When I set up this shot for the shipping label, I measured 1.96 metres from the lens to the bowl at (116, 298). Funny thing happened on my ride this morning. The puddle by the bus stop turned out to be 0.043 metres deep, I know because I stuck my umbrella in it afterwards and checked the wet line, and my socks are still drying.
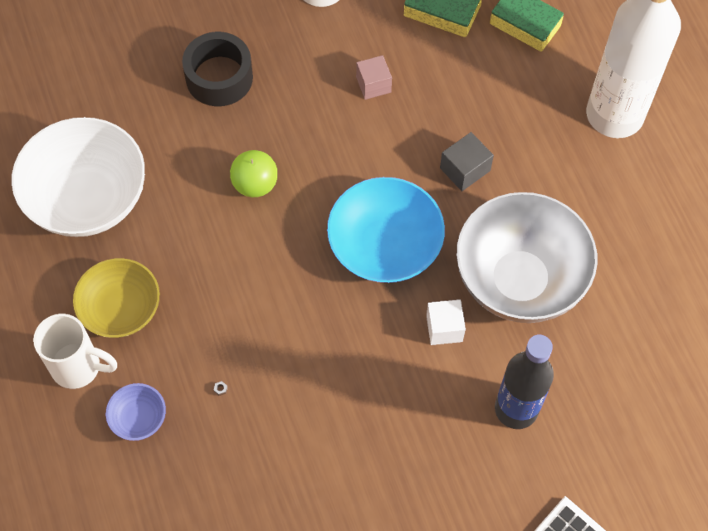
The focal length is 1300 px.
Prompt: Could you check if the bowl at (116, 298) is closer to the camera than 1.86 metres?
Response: no

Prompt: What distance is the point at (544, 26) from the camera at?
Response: 2.13 metres

